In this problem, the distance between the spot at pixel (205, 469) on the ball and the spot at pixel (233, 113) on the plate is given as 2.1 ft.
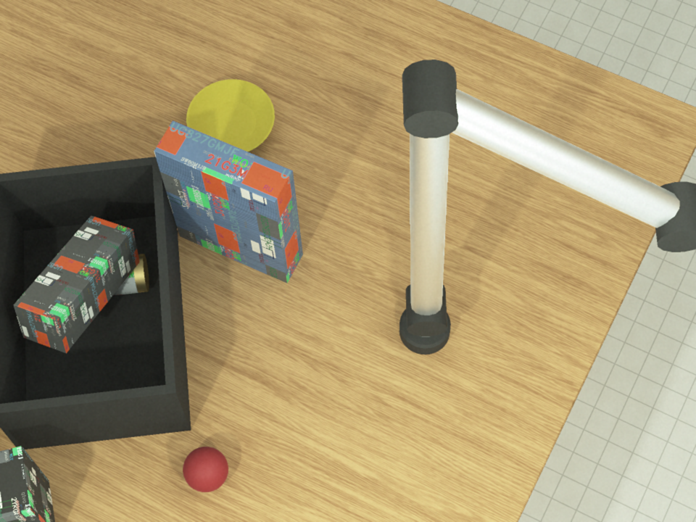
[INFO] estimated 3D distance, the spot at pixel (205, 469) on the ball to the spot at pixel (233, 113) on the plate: 2.1 ft
